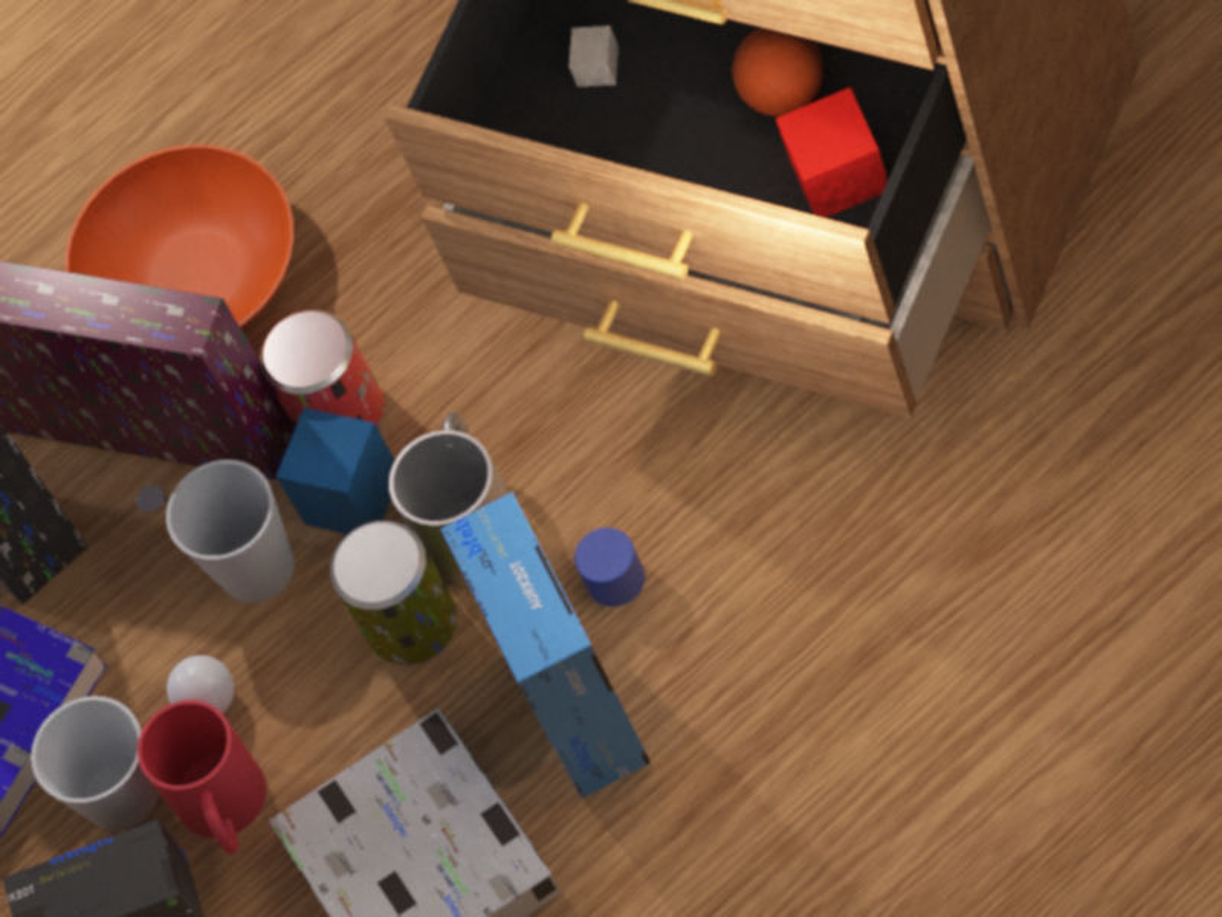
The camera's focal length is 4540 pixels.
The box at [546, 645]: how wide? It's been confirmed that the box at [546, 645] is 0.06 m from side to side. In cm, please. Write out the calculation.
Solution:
Real size = 6.0 cm (given)
Answer: 6.0 cm
